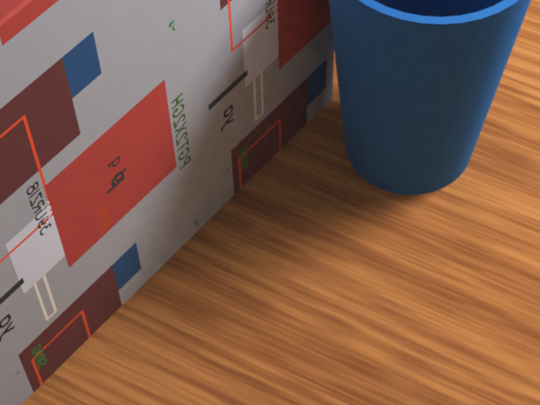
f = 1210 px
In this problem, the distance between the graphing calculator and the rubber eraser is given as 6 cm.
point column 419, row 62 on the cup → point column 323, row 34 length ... 7 cm
